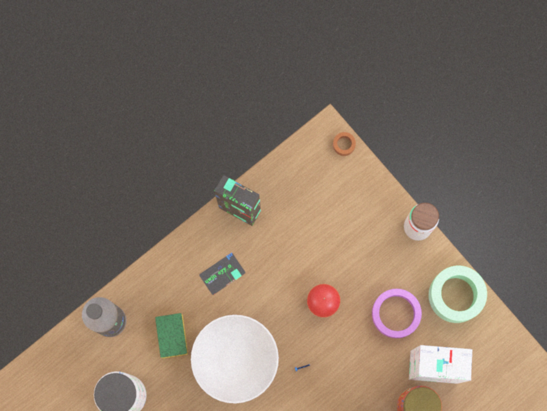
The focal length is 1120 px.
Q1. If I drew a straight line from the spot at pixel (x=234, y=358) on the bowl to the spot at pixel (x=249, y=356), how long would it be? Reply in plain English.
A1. Straight-line distance, the spot at pixel (x=234, y=358) on the bowl to the spot at pixel (x=249, y=356): 0.03 m.

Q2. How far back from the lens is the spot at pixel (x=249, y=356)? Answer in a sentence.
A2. The spot at pixel (x=249, y=356) has a depth from the camera of 2.35 m.

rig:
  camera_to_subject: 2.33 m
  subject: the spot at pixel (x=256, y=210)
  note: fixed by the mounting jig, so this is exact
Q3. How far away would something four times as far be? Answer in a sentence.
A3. That would be 9.32 m.

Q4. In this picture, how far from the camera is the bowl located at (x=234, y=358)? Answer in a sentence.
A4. The z-distance from the camera to the bowl located at (x=234, y=358) is 2.35 m.

